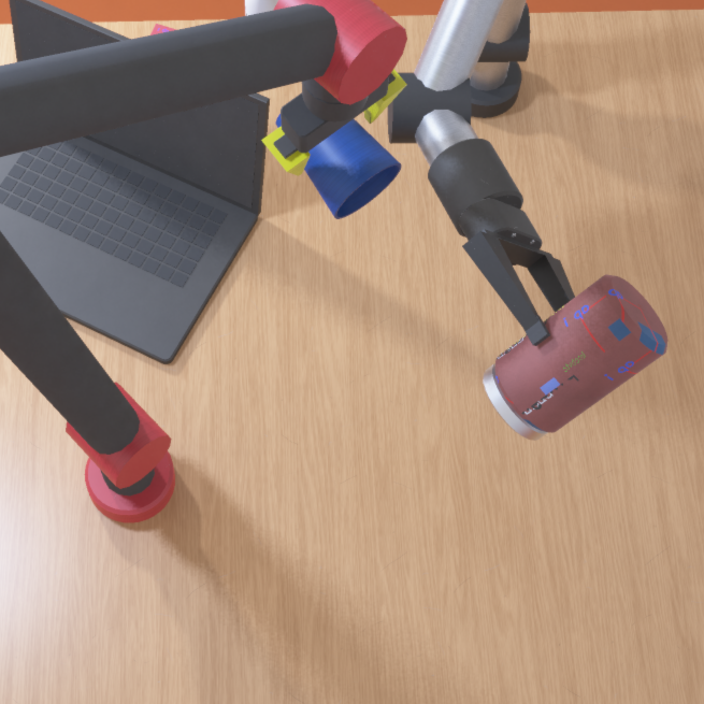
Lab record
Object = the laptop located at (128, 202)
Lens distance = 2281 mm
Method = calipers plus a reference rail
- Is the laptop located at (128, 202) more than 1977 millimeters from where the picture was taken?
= Yes.
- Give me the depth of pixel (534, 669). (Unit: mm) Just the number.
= 2018
